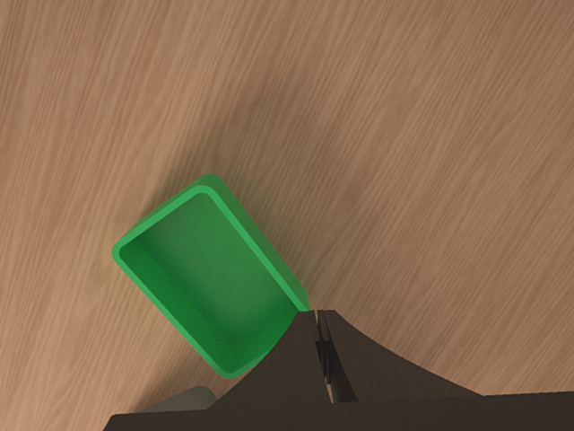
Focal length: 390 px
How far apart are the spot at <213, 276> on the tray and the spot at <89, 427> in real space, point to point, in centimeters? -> 17.4
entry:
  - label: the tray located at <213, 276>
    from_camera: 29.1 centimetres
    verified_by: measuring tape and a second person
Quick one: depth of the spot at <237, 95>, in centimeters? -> 25.8
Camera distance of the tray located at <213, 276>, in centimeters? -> 29.1
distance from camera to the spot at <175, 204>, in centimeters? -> 24
